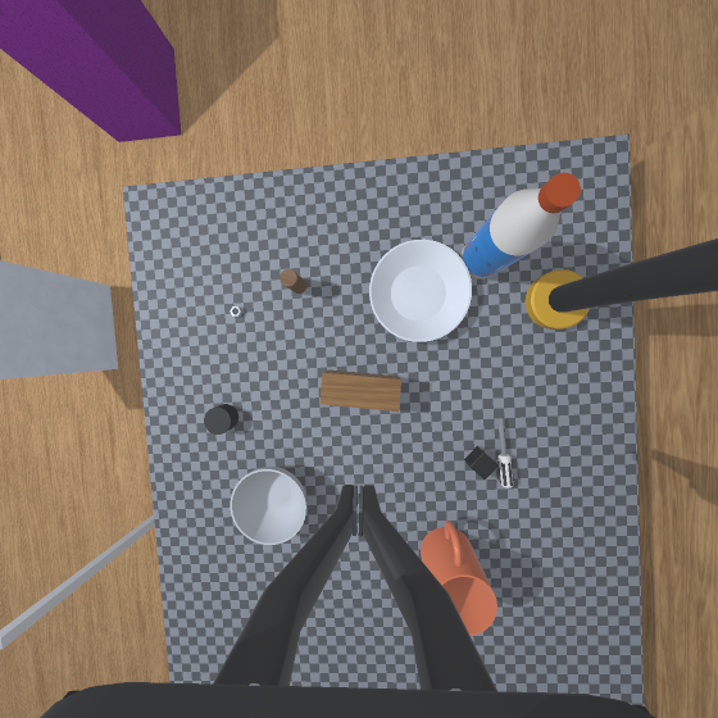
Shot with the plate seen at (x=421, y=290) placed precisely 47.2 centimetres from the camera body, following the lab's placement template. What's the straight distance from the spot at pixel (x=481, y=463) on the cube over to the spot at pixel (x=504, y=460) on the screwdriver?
4.2 centimetres
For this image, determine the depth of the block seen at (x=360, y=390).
43.7 centimetres
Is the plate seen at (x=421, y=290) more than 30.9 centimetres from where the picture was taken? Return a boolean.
true
